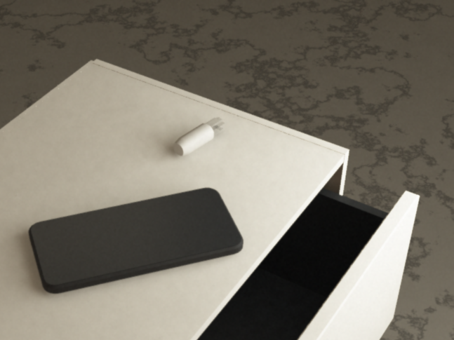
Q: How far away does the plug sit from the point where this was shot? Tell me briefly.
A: Maybe 29.5 inches.
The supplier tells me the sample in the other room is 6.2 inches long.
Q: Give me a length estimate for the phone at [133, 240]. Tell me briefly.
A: around 5.7 inches
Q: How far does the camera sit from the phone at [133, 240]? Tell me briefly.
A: Maybe 26.2 inches.
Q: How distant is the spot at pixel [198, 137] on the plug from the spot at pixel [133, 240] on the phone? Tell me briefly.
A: Close to 5 inches.
